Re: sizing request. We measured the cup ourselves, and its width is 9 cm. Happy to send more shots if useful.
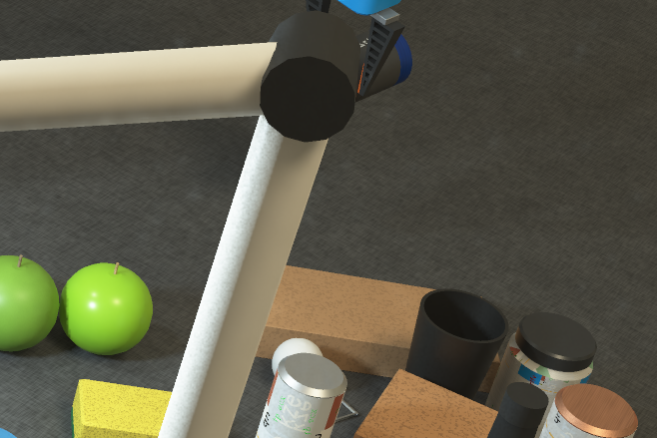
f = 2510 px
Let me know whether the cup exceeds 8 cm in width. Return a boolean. true
